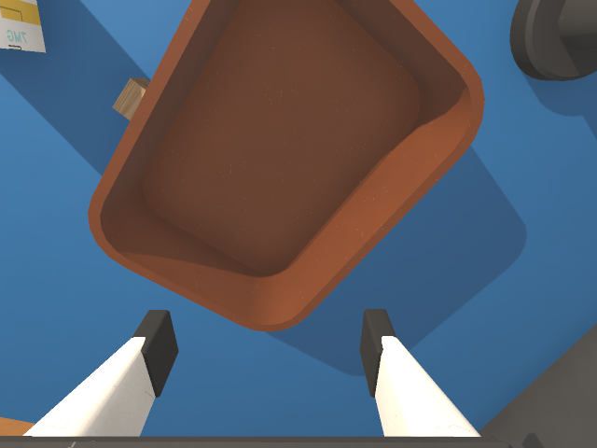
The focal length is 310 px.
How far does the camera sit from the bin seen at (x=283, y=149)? 10.9 inches
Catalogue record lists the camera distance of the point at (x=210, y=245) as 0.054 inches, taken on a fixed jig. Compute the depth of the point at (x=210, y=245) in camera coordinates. It looks closer to 12.3 inches, so I'd double-check that 0.054 inches.
